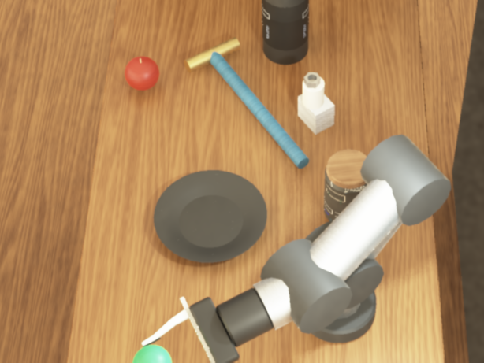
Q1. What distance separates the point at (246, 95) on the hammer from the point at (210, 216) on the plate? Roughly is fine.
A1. The distance is about 0.3 metres.

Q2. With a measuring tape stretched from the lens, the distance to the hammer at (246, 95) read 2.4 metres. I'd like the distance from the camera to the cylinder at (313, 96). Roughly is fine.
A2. The camera is 2.3 metres from the cylinder at (313, 96).

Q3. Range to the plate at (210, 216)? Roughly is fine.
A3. The depth is 2.2 metres.

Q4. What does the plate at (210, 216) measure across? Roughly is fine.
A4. 0.2 metres

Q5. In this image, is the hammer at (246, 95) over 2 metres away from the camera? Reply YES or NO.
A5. YES

